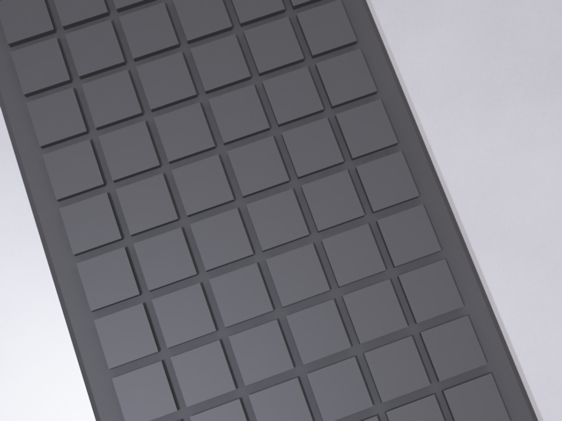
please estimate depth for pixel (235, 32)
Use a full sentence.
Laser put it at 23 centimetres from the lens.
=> Relative to the camera, pixel (235, 32) sits at a depth of 23 centimetres.
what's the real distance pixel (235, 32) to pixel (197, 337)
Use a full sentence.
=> In the real scene, pixel (235, 32) and pixel (197, 337) are separated by 8.5 centimetres, point to point.
